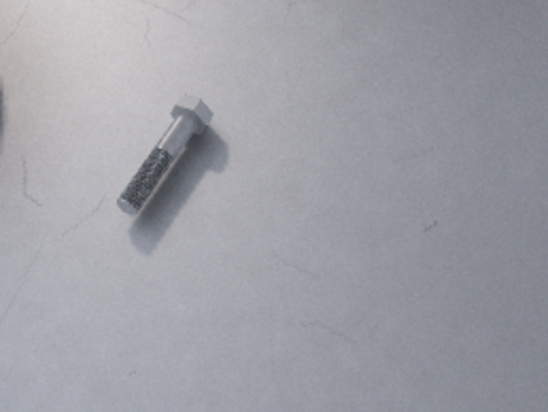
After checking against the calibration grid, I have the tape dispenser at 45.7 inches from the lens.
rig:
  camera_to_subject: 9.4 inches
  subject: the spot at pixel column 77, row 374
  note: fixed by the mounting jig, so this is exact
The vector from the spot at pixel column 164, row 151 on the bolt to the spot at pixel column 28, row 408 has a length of 2.7 inches.
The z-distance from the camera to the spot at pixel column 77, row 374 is 9.4 inches.
